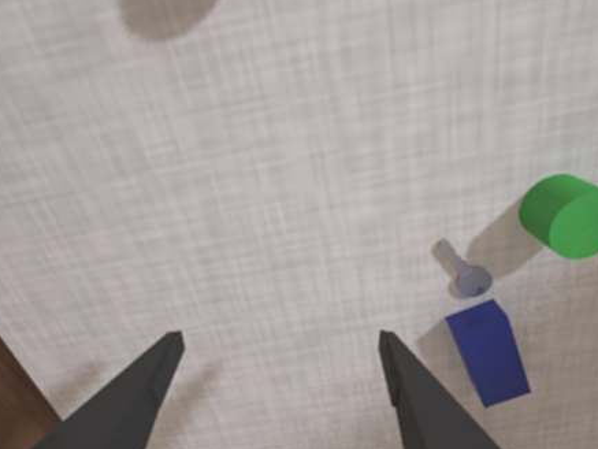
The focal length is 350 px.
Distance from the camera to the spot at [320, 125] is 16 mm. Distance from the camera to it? It looks closer to 16.3 centimeters, so I'd double-check that 16 mm.
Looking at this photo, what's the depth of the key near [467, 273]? ~19.7 centimeters
